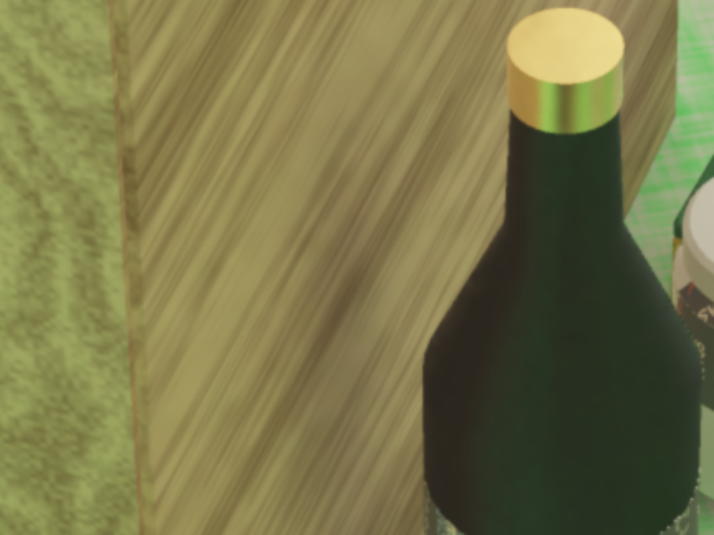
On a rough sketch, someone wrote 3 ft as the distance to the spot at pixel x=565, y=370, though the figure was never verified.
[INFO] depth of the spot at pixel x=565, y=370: 5 ft
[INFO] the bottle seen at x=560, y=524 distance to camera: 5 ft
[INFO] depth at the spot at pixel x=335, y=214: 5 ft
